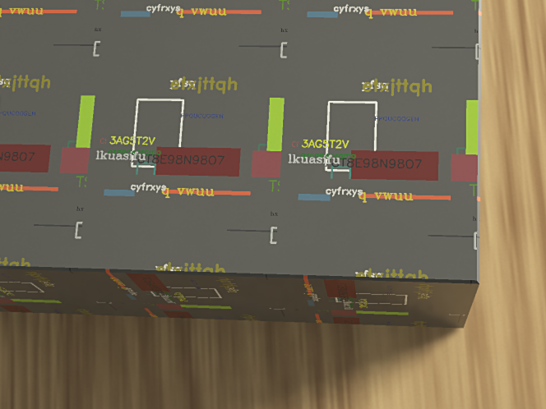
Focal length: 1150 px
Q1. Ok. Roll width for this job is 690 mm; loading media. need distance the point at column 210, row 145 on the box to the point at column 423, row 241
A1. It's about 65 mm.

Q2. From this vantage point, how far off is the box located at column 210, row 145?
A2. It's about 320 mm away.

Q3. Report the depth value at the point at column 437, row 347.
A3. Depth: 366 mm.

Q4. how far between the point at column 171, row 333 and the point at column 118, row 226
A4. Estimated: 71 mm.

